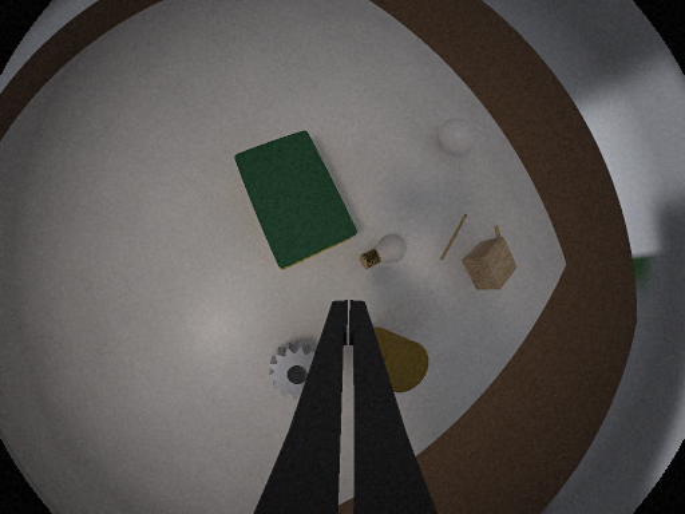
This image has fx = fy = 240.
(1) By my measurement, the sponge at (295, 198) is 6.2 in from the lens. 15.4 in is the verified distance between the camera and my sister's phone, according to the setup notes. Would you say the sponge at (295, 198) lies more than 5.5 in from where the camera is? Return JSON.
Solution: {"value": true}
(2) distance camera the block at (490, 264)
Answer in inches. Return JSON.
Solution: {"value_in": 7}
